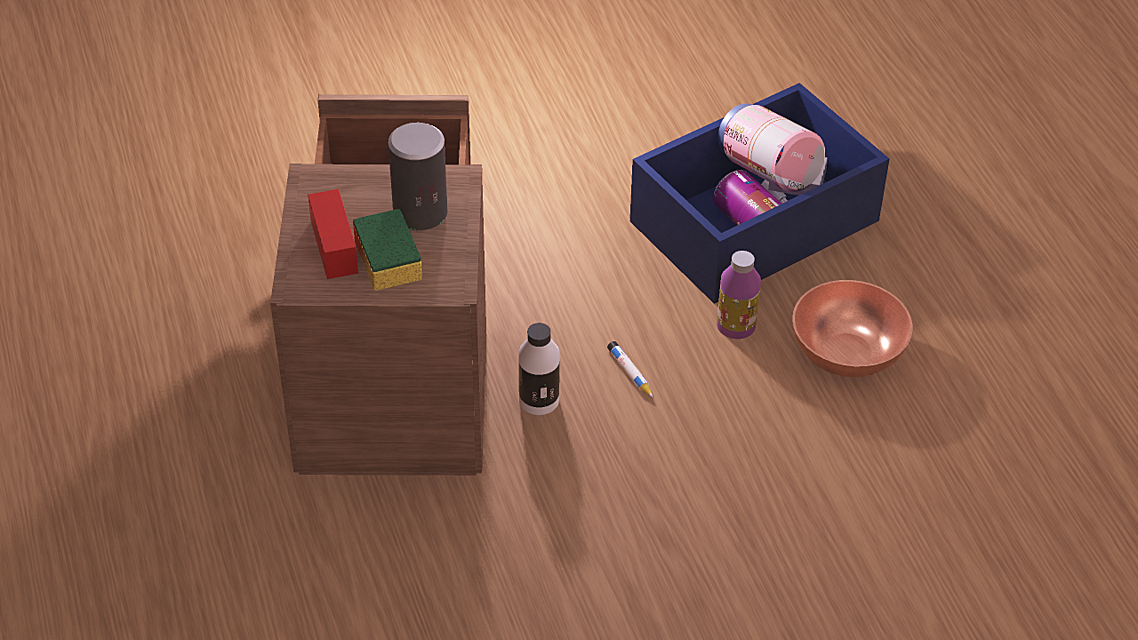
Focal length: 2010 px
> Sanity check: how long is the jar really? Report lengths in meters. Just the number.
0.16
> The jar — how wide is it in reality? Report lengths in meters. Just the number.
0.09
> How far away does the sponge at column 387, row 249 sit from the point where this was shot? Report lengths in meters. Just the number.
2.35
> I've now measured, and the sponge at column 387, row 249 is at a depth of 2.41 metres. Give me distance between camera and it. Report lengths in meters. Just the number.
2.41
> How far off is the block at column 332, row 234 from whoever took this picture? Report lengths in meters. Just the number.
2.42
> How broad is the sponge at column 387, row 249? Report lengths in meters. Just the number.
0.07
